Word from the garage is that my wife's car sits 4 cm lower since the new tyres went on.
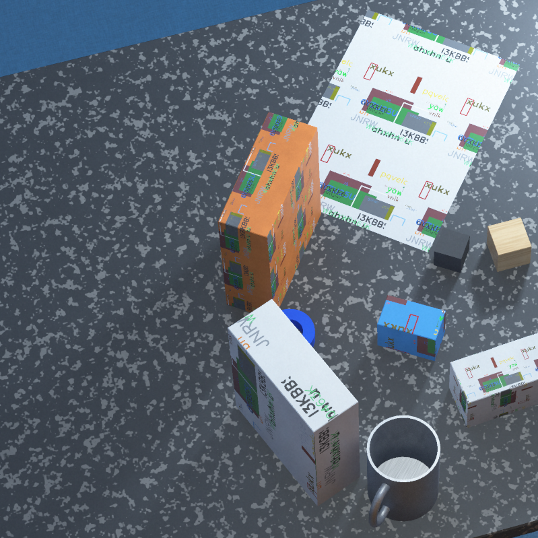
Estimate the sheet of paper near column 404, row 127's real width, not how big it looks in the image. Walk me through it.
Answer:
Depth ≈ 342.7 cm
Edge pixels: (324, 91), (471, 163)
Span in pixels = sqrt((471 - 324)^2 + (163 - 91)^2) = 164 px
Focal length ≈ 2740 px
Physical span = depth * span in pixels / focal length = 342.7 * 164 / 2740 = 20.5 cm
